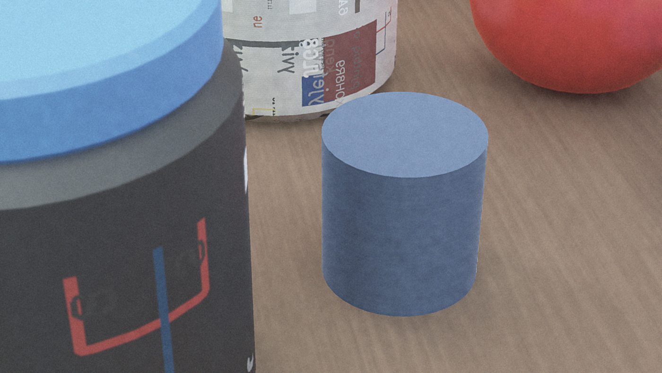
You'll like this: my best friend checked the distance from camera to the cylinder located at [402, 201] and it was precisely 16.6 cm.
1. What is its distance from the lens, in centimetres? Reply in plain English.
16.6 cm from the camera.
